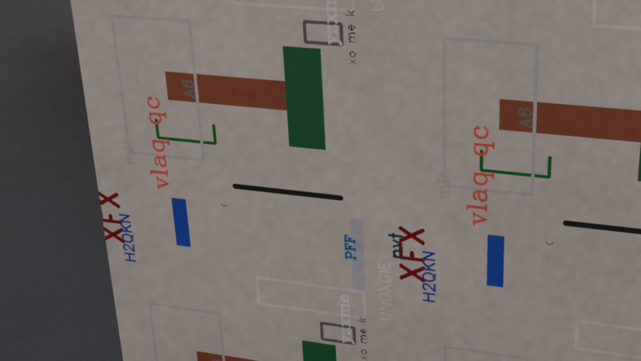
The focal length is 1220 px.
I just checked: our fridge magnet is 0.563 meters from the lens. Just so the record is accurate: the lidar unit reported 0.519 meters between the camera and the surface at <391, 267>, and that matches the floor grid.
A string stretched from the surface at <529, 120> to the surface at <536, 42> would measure 0.032 meters.
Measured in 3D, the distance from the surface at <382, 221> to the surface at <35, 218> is 0.48 meters.
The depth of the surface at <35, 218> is 0.925 meters.
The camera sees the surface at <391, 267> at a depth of 0.519 meters.
